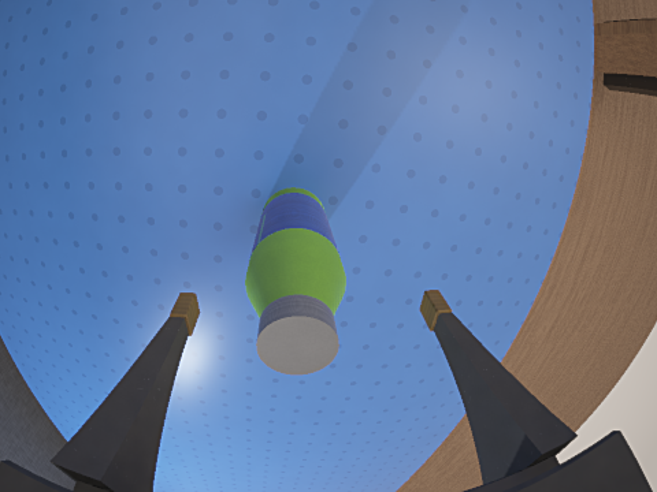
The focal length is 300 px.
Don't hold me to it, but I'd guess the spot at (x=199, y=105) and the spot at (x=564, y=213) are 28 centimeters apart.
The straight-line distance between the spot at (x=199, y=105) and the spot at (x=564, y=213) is 36.1 centimeters.
